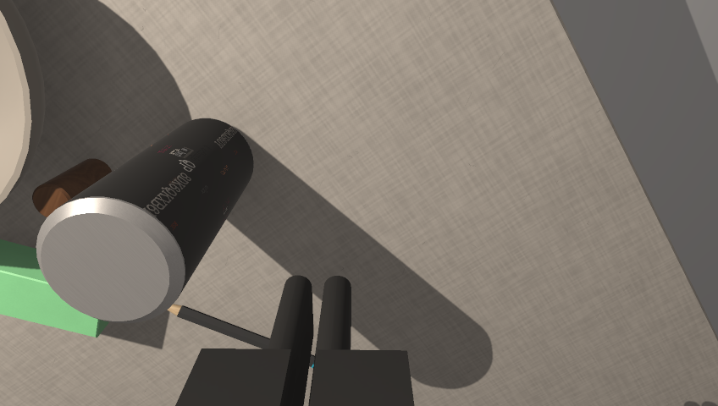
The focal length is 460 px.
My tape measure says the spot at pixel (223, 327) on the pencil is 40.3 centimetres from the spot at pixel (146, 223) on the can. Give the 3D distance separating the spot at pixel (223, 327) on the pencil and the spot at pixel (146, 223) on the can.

I get 40.3 centimetres.

